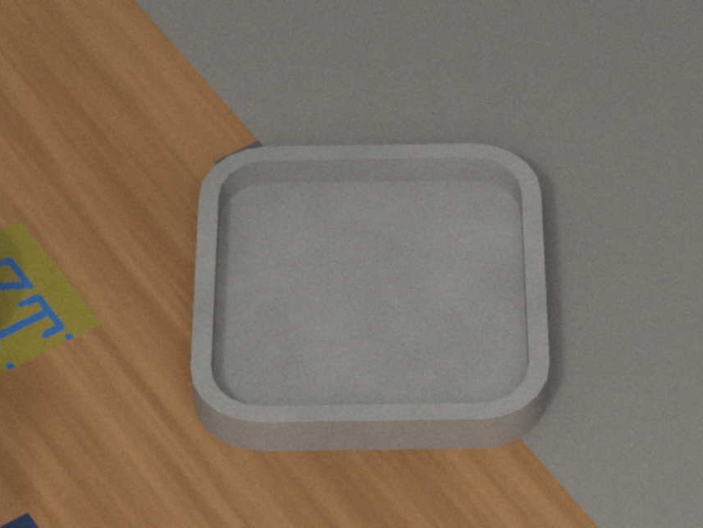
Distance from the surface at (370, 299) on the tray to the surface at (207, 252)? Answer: approx. 4.7 cm
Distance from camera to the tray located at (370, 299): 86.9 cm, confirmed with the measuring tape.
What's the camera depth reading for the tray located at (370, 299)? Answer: 86.9 cm
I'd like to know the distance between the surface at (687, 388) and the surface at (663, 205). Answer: approx. 6.8 cm
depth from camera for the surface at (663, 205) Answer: approx. 89.4 cm
